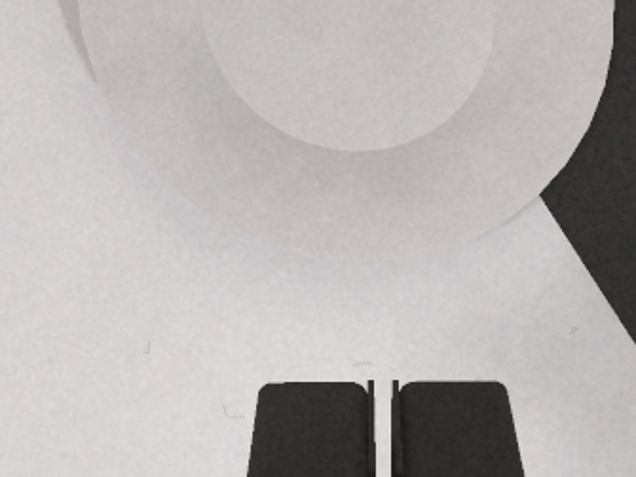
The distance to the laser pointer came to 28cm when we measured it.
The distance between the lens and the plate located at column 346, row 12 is 37cm.
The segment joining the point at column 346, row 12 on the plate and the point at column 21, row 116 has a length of 11cm.
